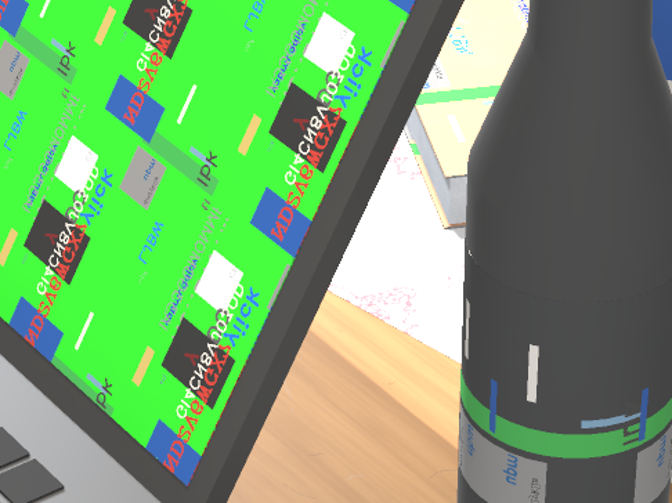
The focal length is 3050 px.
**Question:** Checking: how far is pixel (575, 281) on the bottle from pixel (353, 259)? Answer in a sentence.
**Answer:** Going straight from pixel (575, 281) on the bottle to pixel (353, 259) covers 23 centimeters.

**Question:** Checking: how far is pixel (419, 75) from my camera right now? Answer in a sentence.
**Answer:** The range from the camera to pixel (419, 75) is 84 centimeters.

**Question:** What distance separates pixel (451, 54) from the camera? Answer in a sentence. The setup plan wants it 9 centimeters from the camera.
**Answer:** The distance from the camera to pixel (451, 54) is 108 centimeters.

